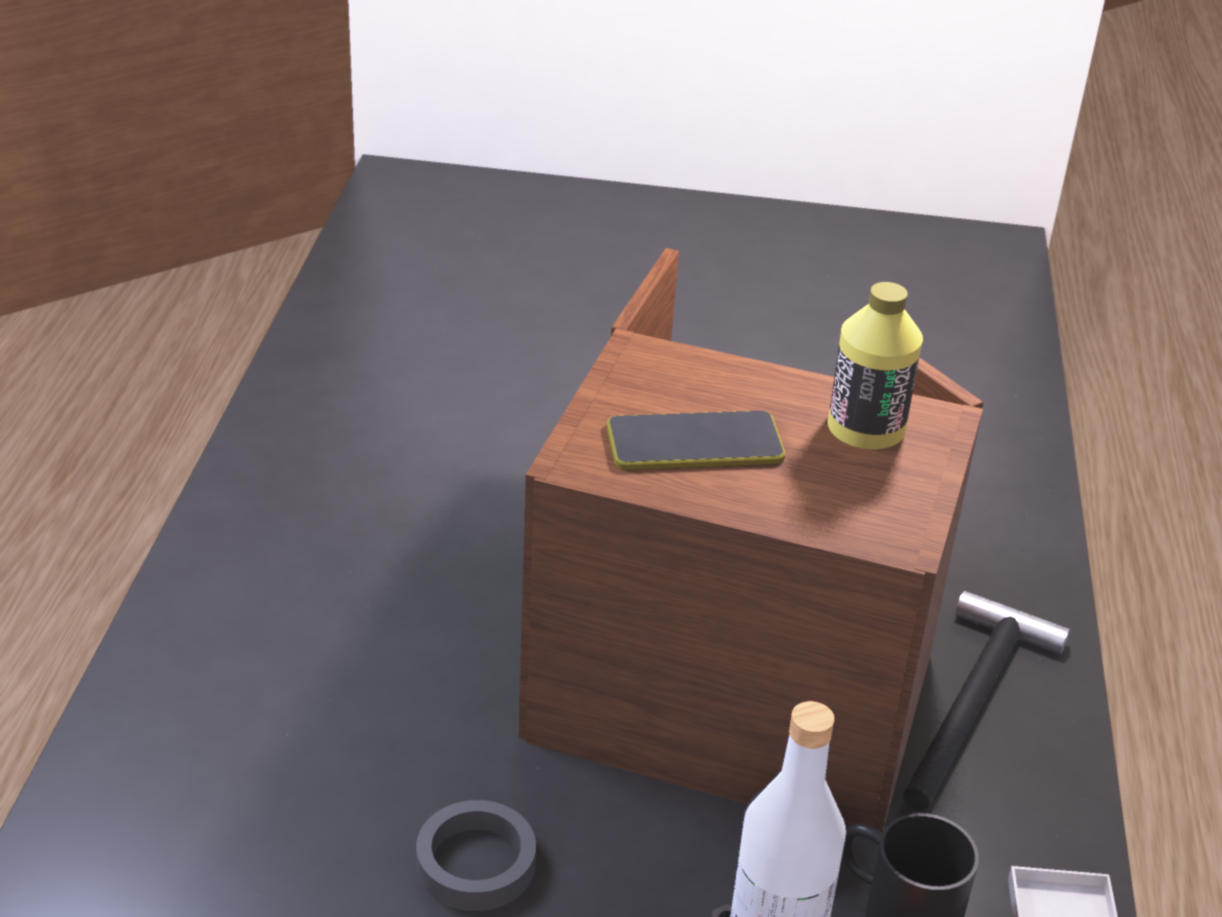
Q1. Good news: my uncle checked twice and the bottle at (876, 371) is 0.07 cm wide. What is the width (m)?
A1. That 0.07 cm doesn't fit this picture. I'd estimate 0.07 m.

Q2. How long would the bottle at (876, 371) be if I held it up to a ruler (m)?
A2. Maybe 0.15 m.

